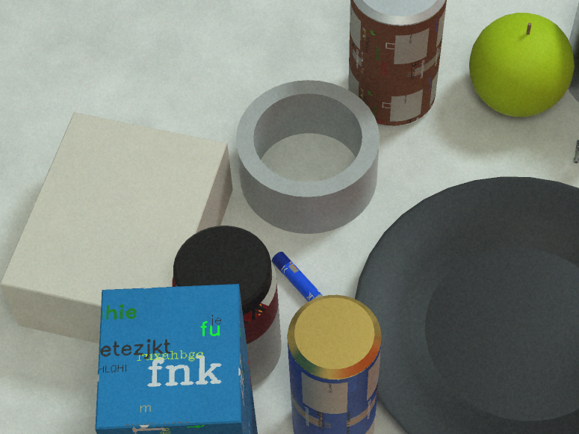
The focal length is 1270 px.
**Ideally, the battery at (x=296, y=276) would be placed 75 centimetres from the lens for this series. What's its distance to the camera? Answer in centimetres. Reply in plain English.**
The camera is separated from the battery at (x=296, y=276) by 87.2 centimetres.

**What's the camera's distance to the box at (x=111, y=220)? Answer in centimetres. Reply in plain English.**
The box at (x=111, y=220) has a depth from the camera of 84.2 centimetres.

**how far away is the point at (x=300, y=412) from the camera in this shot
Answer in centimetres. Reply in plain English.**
The distance between the lens and the point at (x=300, y=412) is 76.2 centimetres.

